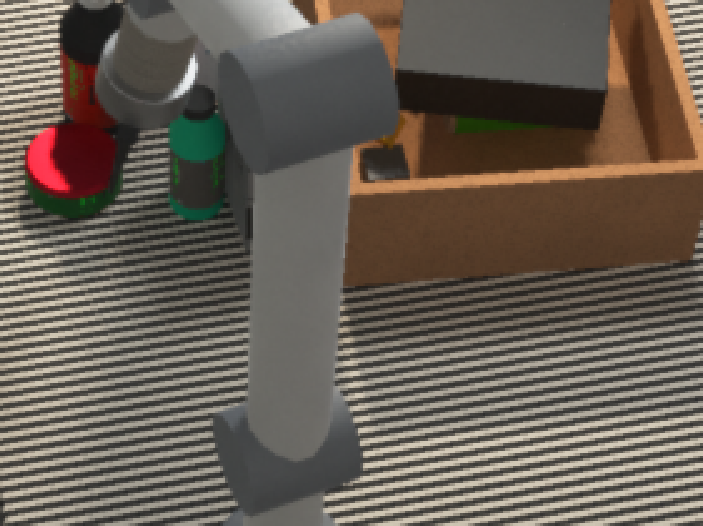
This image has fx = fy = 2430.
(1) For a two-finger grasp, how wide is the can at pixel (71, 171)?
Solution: 7 centimeters.
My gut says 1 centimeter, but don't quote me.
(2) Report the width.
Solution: 7 centimeters.
